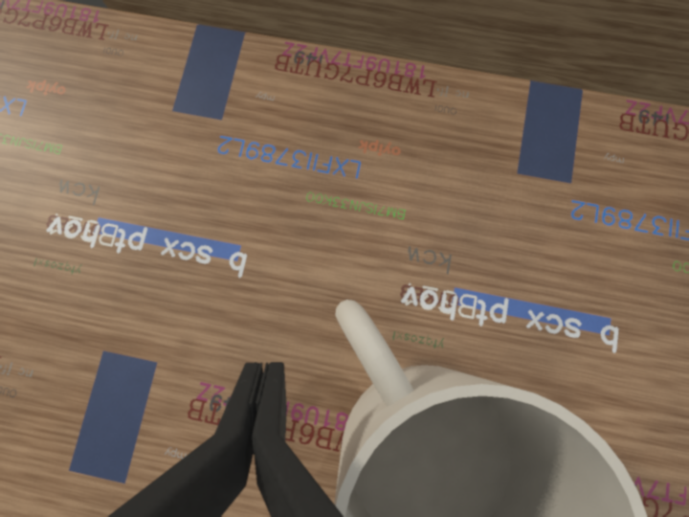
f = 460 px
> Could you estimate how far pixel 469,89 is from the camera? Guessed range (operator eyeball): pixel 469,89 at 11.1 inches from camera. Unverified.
9.9 inches
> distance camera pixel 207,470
3.8 inches
